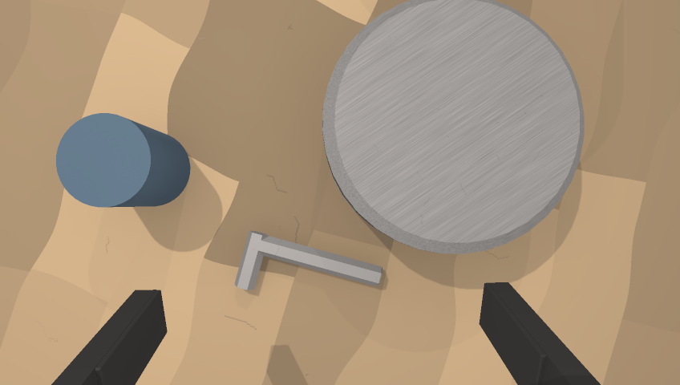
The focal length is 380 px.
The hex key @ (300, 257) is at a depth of 145mm.
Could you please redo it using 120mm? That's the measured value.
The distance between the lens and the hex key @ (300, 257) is 120mm.
